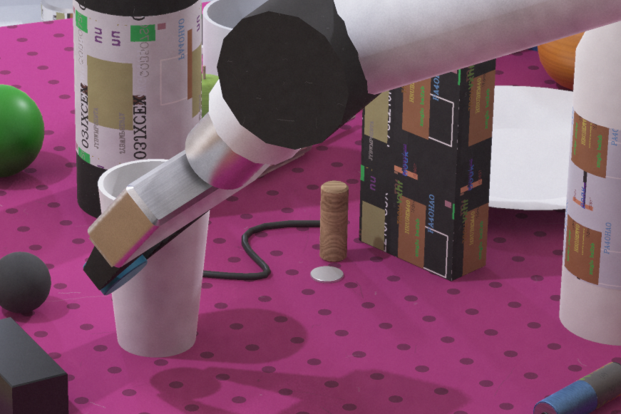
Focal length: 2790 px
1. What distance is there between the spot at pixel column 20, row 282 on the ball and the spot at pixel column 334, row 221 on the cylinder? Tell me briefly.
Close to 0.7 feet.
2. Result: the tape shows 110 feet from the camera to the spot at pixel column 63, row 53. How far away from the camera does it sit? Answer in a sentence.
That 110 feet doesn't fit this picture. I'd estimate 7.3 feet.
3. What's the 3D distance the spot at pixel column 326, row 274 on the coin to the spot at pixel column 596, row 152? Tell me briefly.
About 0.7 feet.
